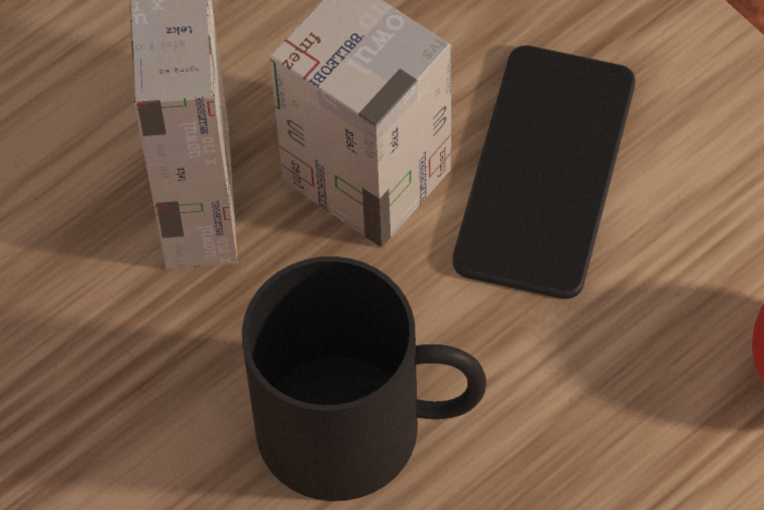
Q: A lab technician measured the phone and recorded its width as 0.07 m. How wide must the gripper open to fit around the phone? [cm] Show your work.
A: True span ~ 7.0 cm (given)
There's nothing to calculate: the width is 7.0 cm.
